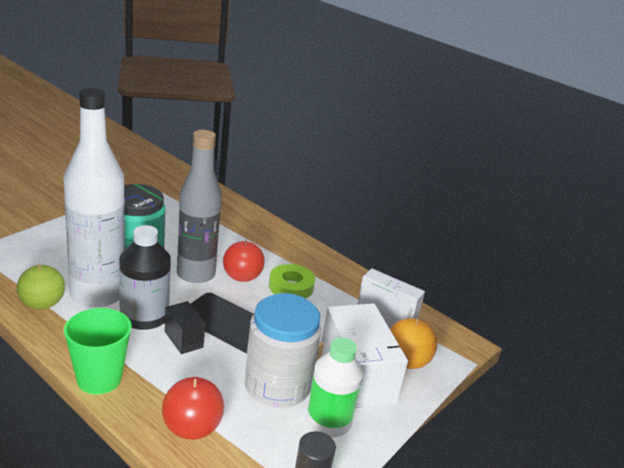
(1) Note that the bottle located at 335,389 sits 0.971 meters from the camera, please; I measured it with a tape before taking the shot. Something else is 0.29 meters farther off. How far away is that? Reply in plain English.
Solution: That would be 1.261 meters.
